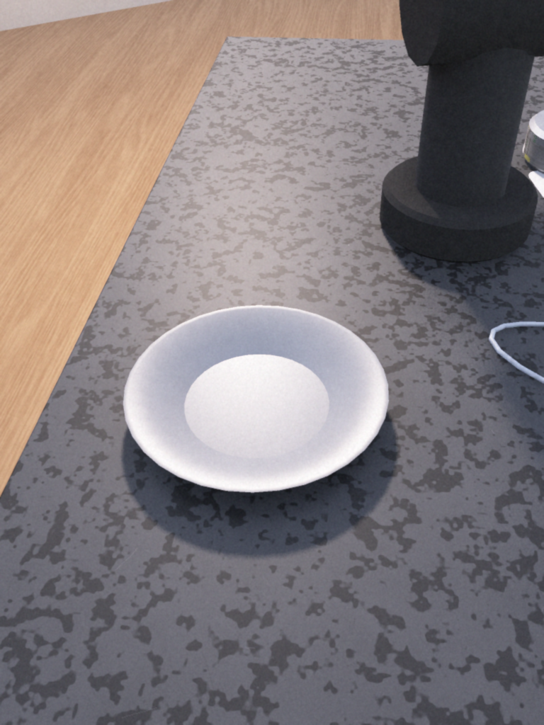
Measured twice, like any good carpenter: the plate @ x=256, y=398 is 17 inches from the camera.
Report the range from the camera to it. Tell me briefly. That's 17 inches.
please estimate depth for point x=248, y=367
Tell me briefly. 17.8 inches.
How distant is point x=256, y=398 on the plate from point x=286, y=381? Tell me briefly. I get 0.9 inches.
